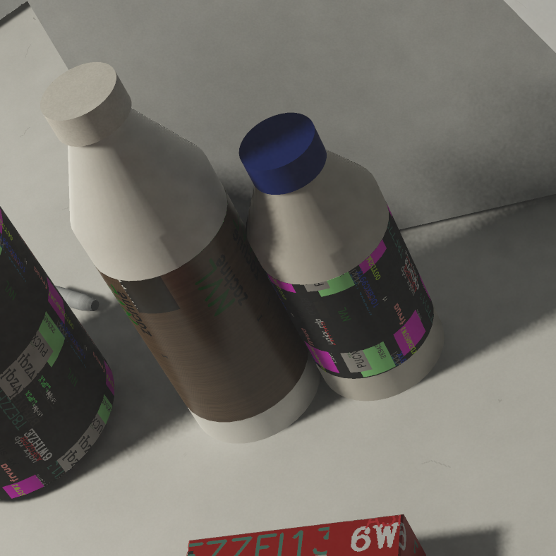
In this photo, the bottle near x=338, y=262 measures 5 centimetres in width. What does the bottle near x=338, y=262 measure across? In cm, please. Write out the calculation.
Actual size = 5.0 cm (as stated)
Answer: 5.0 cm
